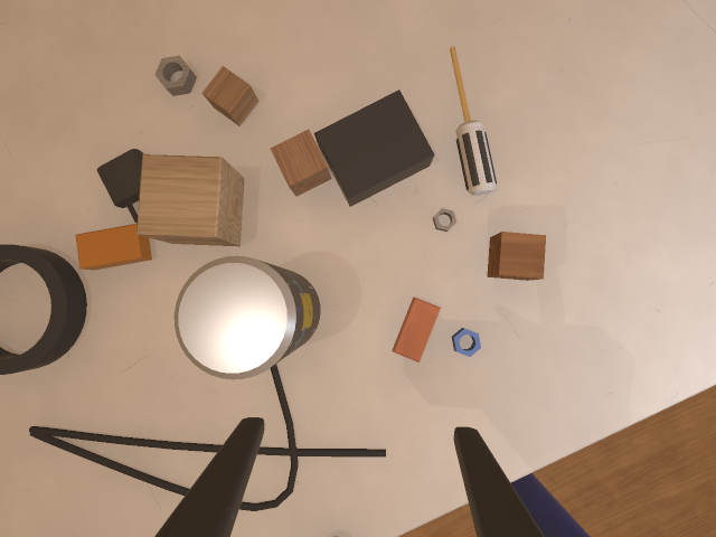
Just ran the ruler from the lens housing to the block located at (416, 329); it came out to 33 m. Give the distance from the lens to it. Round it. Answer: About 33 cm, going by the photo. Is 33 m a typo?
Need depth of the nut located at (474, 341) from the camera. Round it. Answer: roughly 34 cm
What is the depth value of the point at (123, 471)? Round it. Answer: roughly 34 cm
